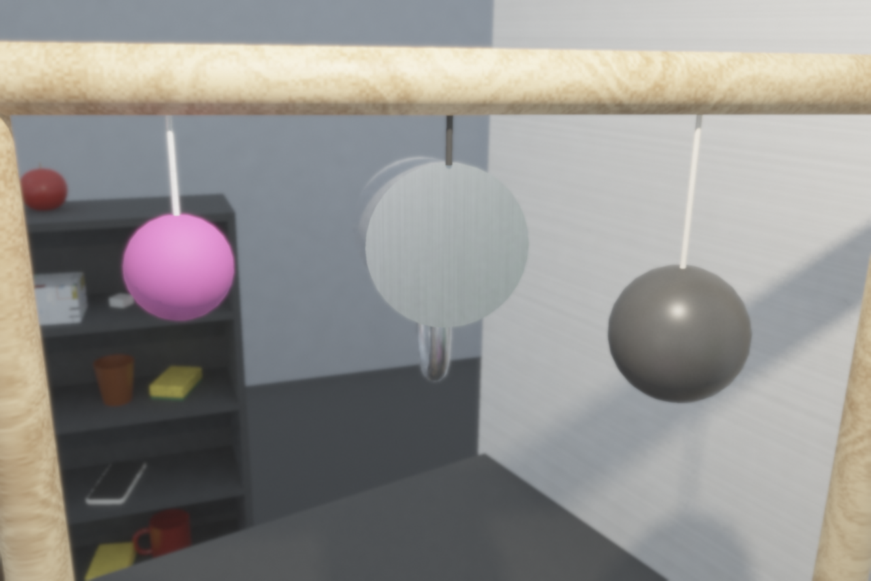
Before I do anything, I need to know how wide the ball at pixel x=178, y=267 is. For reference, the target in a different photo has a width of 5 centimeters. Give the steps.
Depth ≈ 31.7 cm
Edges: (134, 298), (223, 236)
Size in pixels = √((223 − 134)² + (298 − 236)²) = 108 px
Focal length ≈ 810 px
Real size = depth × size in pixels / focal length = 31.7 × 108 / 810 = 4.2 cm
